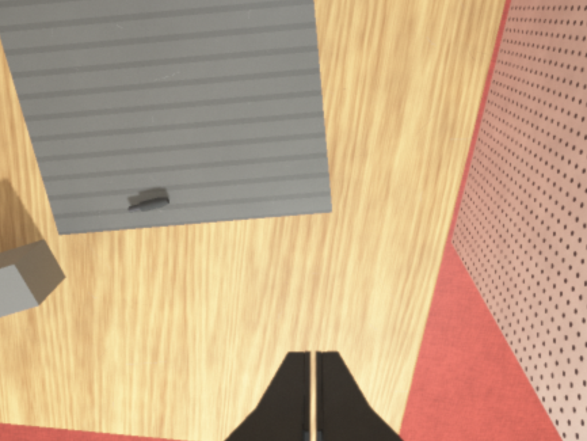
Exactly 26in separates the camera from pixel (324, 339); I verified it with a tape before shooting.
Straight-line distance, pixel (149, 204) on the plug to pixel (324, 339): 11in.
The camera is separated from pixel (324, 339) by 26in.
